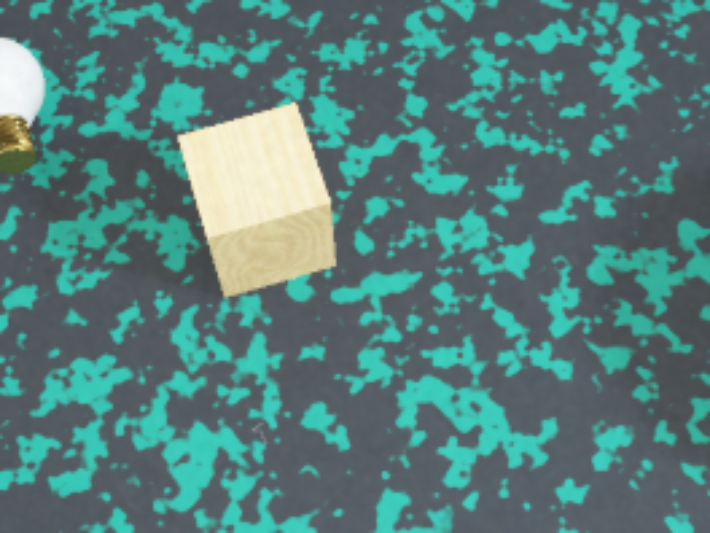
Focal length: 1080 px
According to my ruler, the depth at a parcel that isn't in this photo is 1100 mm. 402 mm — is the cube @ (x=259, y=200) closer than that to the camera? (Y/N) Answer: Y.
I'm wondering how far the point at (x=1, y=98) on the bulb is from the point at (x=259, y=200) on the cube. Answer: 85 mm.
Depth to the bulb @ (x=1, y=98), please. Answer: 298 mm.
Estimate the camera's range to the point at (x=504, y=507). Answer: 260 mm.
